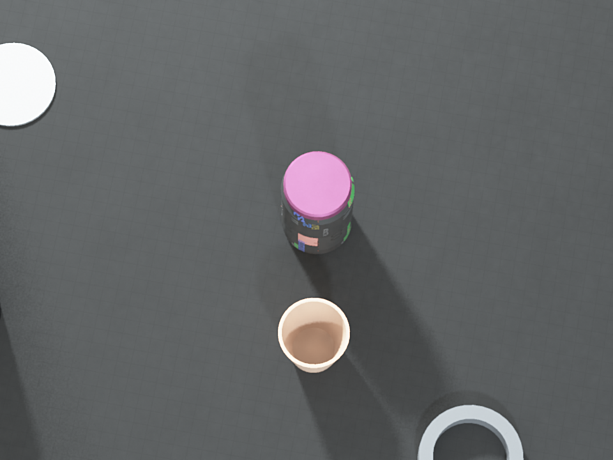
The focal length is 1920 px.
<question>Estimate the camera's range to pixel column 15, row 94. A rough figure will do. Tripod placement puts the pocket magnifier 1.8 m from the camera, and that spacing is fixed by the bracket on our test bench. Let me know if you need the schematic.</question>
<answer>2 m.</answer>
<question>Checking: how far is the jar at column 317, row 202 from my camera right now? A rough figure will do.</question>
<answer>1.9 m.</answer>
